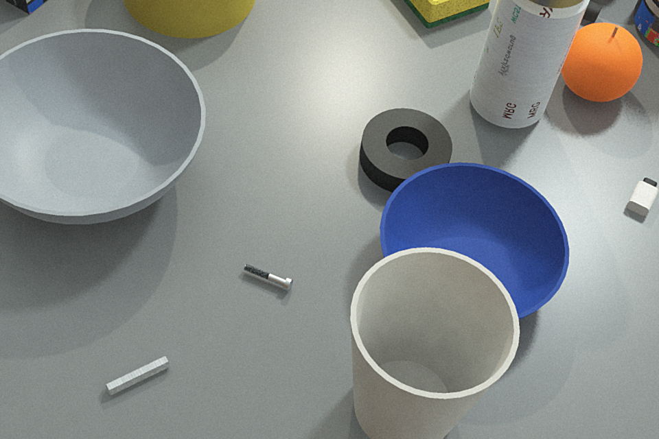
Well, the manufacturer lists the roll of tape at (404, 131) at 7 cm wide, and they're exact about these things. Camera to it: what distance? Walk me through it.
Physical size ≈ 7.0 cm (your figure)
Opposite edges: (361, 166), (441, 123)
Size in the image = √((441 - 361)² + (166 - 123)²) = 91 px
Focal length ≈ 950 px
Depth = focal length × physical size / size in the image = 950 × 7.0 / 91 = 73.1 cm
